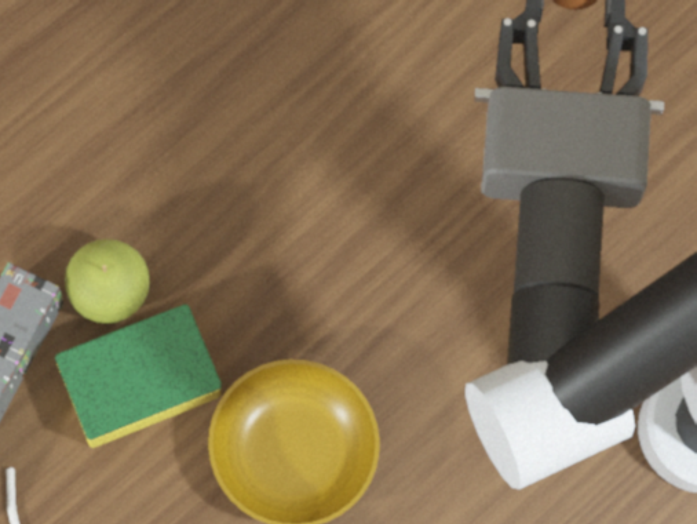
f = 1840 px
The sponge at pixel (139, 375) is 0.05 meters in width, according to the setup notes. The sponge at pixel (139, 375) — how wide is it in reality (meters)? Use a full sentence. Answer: The true width of the sponge at pixel (139, 375) is 0.05 meters.
